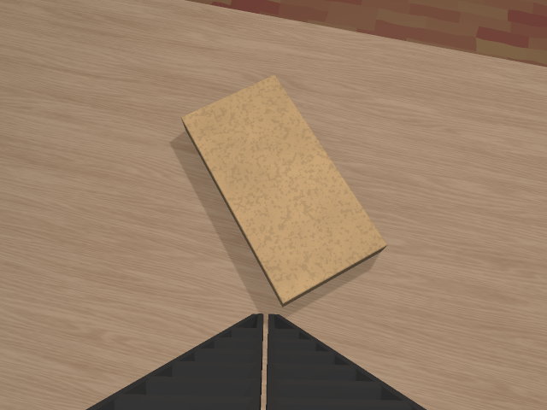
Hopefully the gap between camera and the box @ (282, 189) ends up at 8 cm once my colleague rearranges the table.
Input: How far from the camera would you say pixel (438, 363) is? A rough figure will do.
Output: 40 cm
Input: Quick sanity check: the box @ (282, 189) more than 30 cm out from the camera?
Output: Yes
